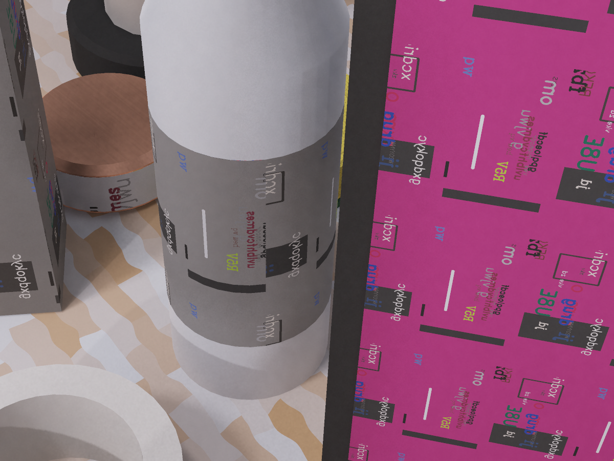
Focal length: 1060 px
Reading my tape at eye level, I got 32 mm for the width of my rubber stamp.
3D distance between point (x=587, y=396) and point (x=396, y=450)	70 mm
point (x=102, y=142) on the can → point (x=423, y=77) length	350 mm
